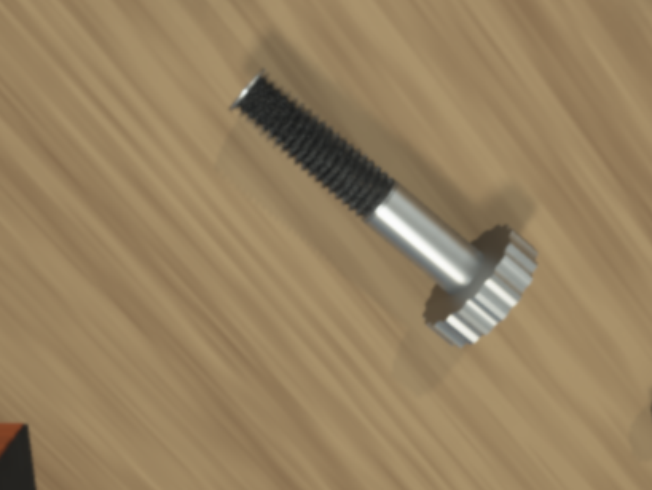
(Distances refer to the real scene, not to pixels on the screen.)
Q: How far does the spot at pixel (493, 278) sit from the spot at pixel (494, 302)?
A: Straight line: 0.007 m.
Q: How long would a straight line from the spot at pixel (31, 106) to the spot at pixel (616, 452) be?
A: About 0.223 m apart.
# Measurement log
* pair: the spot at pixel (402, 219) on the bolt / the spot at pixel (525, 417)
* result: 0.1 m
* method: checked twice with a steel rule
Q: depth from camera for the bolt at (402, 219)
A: It's 0.263 m away.
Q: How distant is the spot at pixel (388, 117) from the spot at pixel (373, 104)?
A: I get 0.006 m.
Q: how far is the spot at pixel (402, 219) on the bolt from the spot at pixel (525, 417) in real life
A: Using the given value, 0.1 m.
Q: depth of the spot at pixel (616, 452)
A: The depth is 0.318 m.
